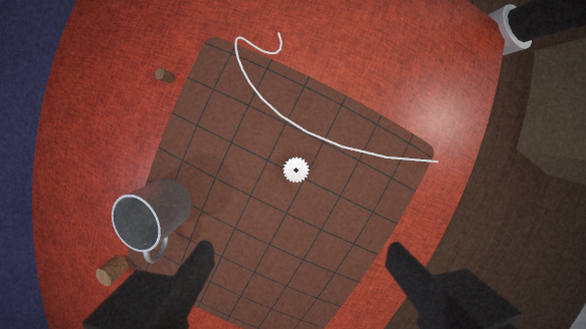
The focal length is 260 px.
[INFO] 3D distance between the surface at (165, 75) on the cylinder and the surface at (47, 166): 36.6 cm
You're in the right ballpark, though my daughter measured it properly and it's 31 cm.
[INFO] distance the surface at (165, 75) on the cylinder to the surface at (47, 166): 31 cm
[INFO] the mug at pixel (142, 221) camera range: 28.4 cm
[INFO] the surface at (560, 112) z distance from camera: 73.7 cm
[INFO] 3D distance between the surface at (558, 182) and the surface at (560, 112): 66.1 cm
